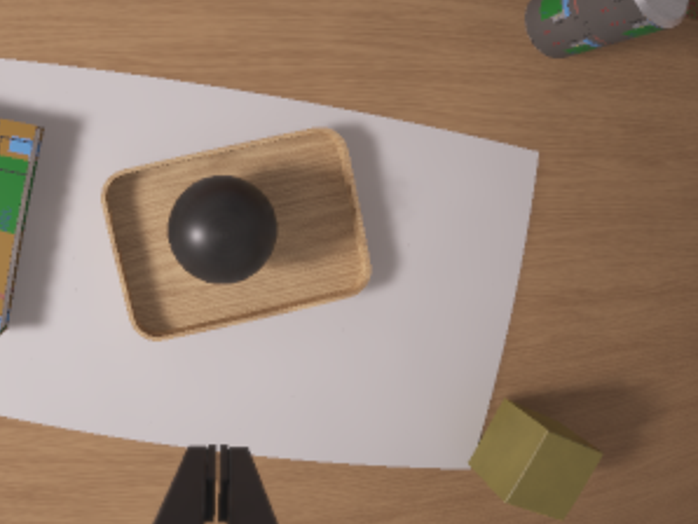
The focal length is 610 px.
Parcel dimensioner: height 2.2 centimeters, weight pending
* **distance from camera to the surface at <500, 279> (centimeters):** 45.5
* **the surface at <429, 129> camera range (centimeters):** 42.4
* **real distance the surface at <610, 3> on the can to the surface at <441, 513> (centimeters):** 39.6
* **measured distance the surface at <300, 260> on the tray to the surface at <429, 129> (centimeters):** 13
